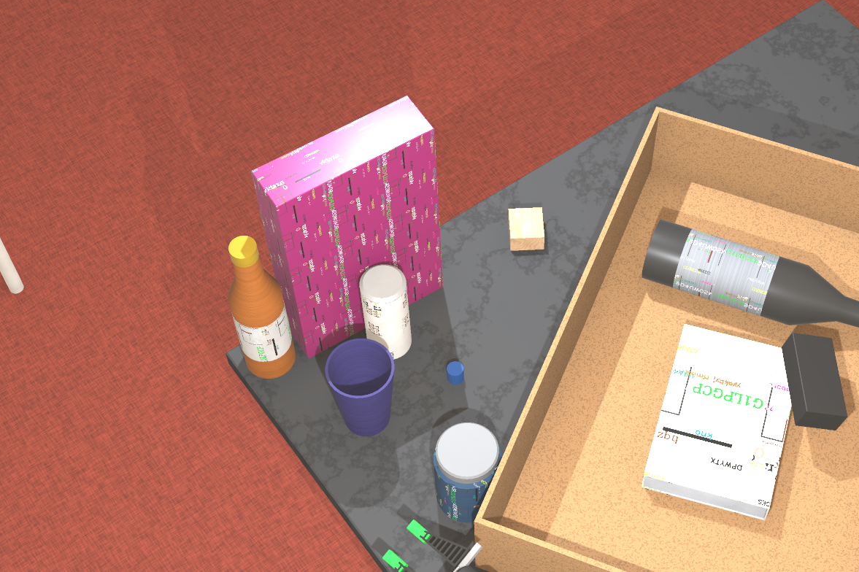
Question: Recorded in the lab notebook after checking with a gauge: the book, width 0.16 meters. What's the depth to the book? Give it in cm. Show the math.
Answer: Real span = 16.0 cm (as stated)
Endpoints: (663, 404), (784, 437)
Span in the image = √((784 − 663)² + (437 − 404)²) = 125 px
Focal length ≈ 1460 px
Distance from the camera = focal length × real span ÷ span in the image = 1460 × 16.0 ÷ 125 = 186.9 cm
